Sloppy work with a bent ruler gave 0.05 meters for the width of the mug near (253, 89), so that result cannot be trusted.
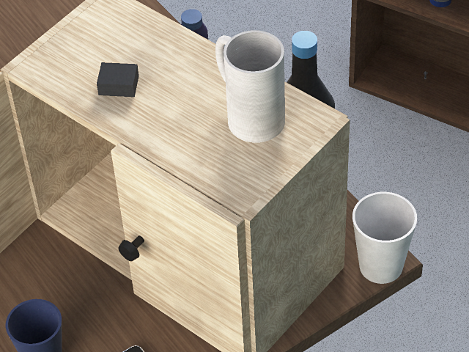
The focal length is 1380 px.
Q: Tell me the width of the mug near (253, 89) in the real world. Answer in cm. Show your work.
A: Distance from the camera ~ 150.9 cm
Edge pixels: (226, 91), (283, 81)
Apparent size = sqrt((283 - 226)**2 + (91 - 81)**2) = 58 px
Actual size = distance from the camera * apparent size / focal length = 150.9 * 58 / 1380 = 6.3 cm
